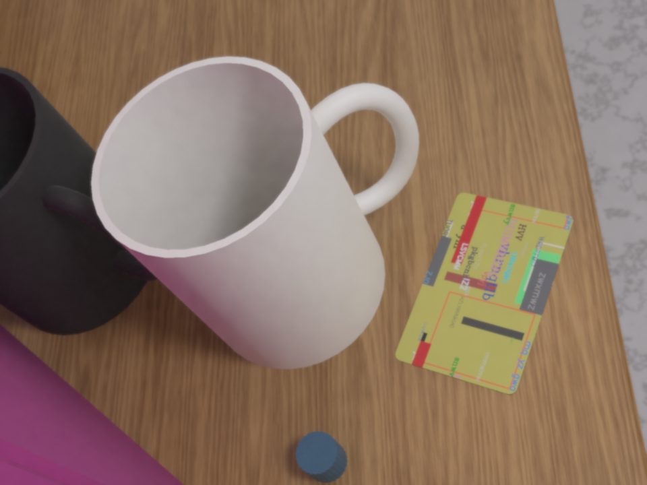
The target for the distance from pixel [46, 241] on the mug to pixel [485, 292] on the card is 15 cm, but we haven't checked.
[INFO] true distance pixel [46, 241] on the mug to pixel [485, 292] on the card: 19 cm
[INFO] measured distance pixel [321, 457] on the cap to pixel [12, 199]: 16 cm
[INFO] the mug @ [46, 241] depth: 37 cm
